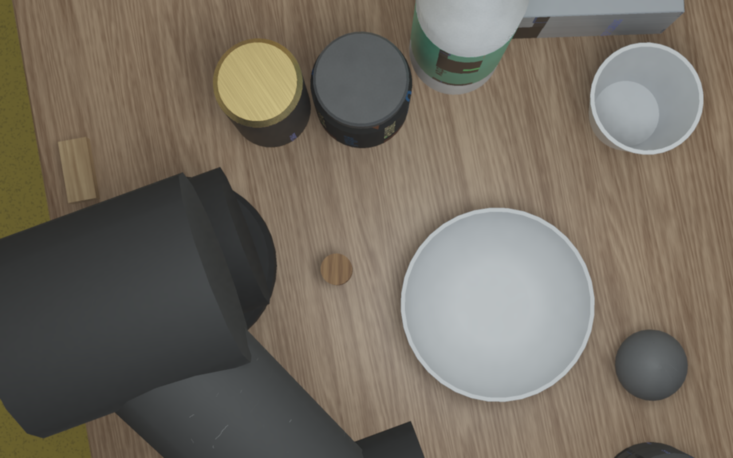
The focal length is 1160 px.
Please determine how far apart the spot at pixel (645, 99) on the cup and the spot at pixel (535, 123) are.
approx. 9.3 cm
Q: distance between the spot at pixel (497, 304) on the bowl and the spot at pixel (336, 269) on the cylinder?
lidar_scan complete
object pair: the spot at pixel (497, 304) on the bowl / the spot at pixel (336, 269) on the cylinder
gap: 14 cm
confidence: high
14 cm
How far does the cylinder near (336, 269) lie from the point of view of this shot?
approx. 94.5 cm
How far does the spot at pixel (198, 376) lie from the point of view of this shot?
approx. 61.6 cm
